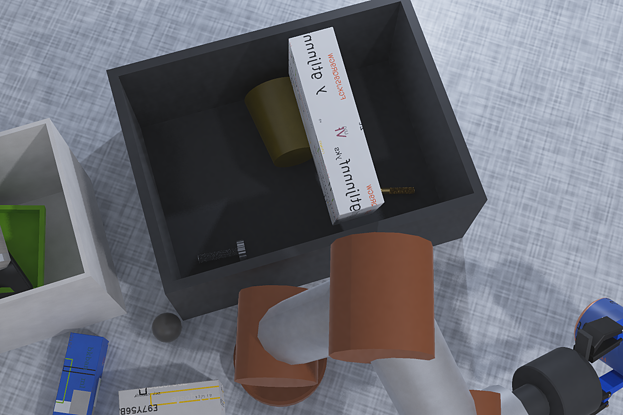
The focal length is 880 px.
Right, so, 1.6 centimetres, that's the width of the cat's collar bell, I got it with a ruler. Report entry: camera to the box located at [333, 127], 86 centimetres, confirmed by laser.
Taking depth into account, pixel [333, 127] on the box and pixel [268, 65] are 18 centimetres apart.
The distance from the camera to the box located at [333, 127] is 86 centimetres.
